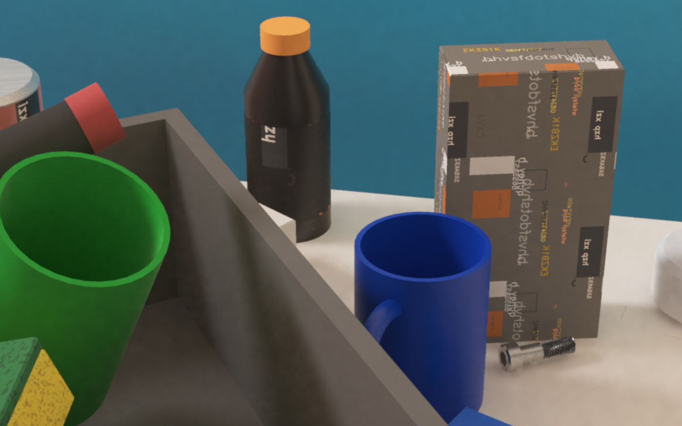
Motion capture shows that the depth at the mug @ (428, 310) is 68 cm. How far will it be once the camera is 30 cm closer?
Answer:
38 cm
